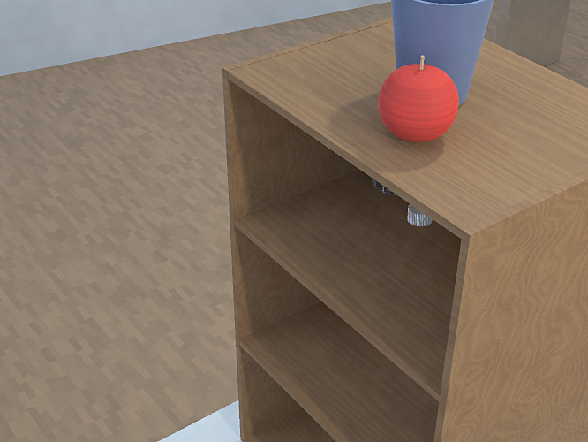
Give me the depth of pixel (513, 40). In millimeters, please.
3234 mm.
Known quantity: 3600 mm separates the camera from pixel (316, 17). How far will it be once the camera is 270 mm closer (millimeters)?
3330 mm.
